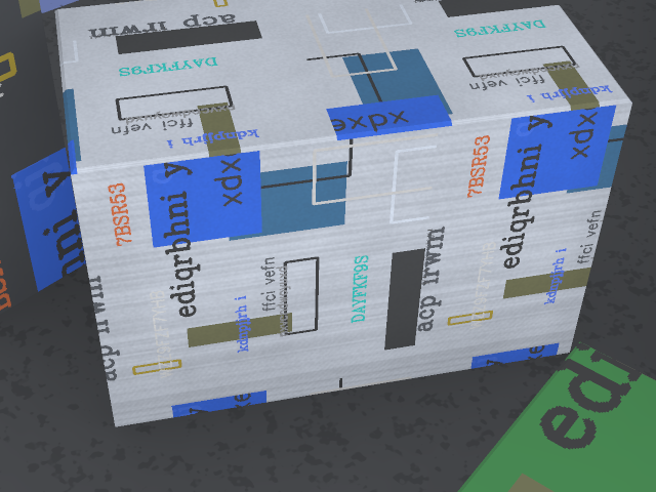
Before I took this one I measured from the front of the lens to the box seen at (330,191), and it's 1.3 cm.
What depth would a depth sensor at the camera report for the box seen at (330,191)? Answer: I think there's been a mix-up: it looks like 23.2 cm, not 1.3 cm.
